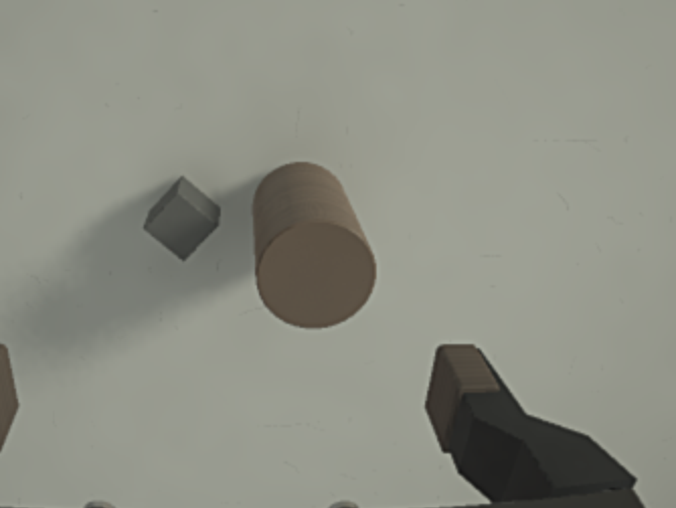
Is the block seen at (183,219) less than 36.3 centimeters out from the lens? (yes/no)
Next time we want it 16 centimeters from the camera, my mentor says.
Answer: Yes.
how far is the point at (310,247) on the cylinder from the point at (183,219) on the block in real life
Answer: About 6 centimeters.
